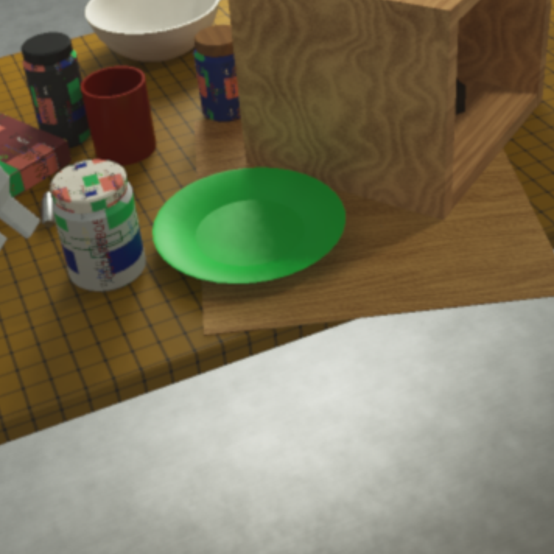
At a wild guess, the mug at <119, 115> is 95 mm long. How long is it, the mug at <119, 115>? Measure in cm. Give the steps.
Depth ≈ 116.0 cm
Endpoints: (110, 67), (127, 163)
Size in pixels = √((127 − 110)² + (163 − 67)²) = 97 px
Focal length ≈ 1020 px
Real size = depth × size in pixels ÷ focal length = 116.0 × 97 ÷ 1020 = 11.0 cm
